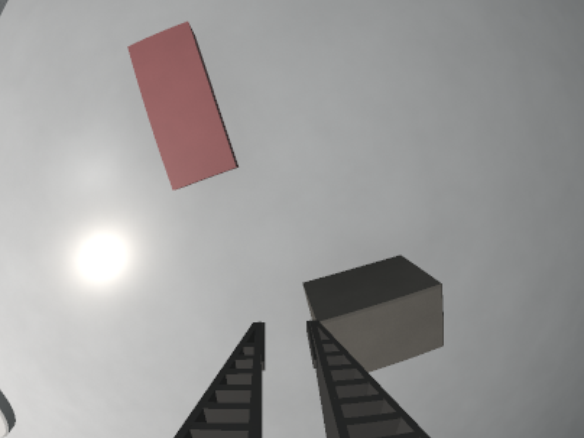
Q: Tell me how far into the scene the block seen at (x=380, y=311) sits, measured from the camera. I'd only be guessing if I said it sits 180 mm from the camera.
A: 161 mm
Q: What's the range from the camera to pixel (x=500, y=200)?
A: 225 mm
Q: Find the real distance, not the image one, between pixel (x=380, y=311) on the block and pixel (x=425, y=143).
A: 124 mm
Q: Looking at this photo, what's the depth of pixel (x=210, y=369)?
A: 223 mm
